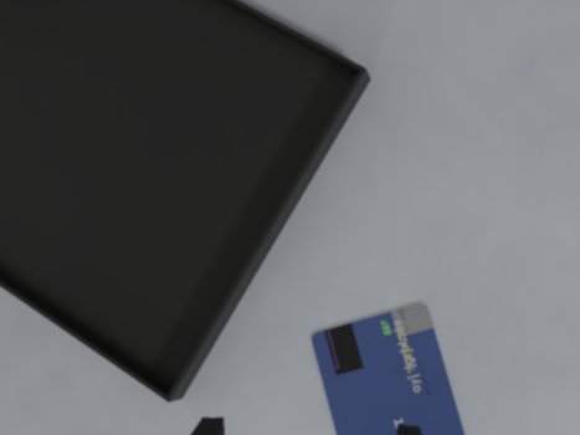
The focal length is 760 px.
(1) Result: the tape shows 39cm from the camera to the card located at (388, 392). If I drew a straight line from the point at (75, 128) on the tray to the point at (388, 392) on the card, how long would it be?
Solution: 23.3cm
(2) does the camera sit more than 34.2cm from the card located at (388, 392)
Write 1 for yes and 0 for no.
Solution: 1
